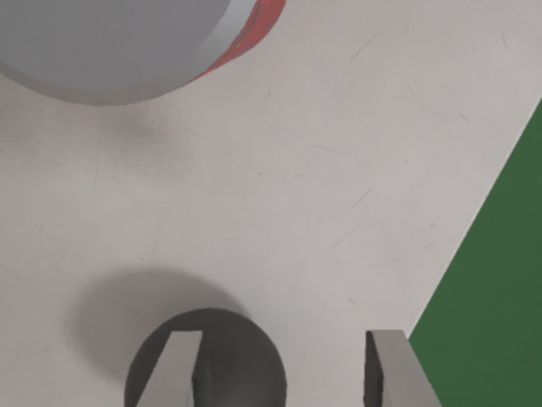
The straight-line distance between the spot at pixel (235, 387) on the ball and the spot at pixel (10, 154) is 13.9 cm.
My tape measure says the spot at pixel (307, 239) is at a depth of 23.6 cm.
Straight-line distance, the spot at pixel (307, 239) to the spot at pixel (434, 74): 8.8 cm.
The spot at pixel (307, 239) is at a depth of 23.6 cm.
